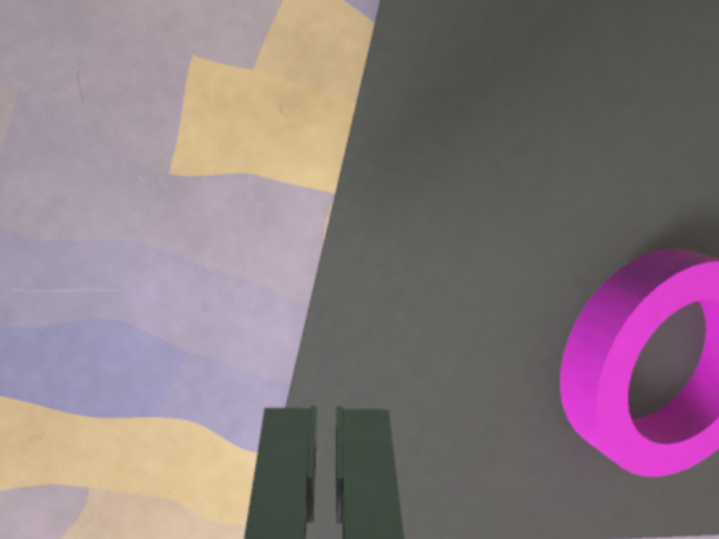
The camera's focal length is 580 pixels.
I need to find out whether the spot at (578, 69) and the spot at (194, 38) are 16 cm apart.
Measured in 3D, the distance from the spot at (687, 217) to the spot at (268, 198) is 20.9 cm.
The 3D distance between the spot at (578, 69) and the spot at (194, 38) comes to 15.6 cm.
